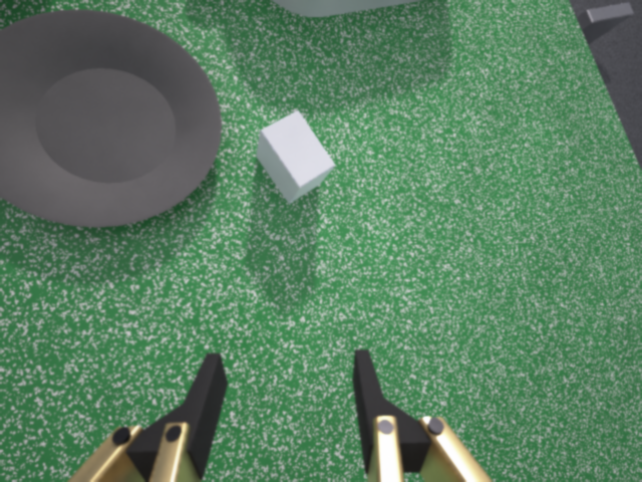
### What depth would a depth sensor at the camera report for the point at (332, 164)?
Roughly 8.6 inches.

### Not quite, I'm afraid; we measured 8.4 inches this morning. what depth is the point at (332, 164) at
8.4 inches.

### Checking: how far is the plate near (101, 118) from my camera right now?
Roughly 8.4 inches.

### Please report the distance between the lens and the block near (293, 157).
Roughly 8.1 inches.

